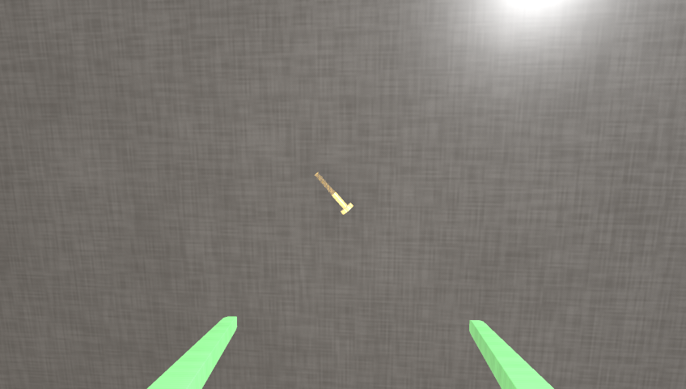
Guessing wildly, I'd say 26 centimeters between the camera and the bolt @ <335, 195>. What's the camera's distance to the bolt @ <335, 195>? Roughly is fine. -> 20 centimeters
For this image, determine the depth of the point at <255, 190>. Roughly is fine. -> 21 centimeters
